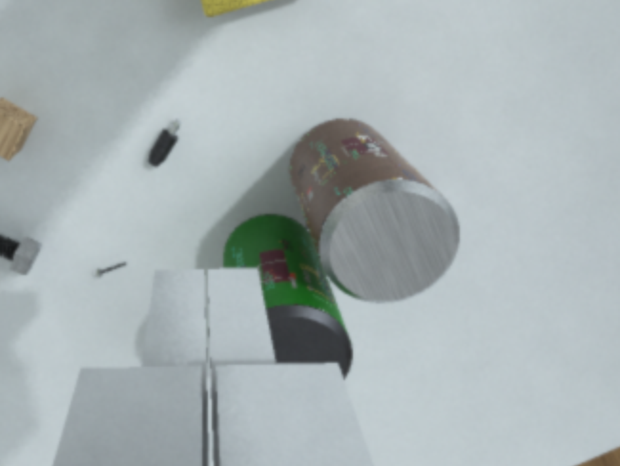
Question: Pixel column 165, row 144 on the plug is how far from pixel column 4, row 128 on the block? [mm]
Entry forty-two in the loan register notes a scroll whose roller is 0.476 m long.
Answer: 101 millimetres

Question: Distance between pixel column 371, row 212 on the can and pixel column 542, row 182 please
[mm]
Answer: 195 millimetres

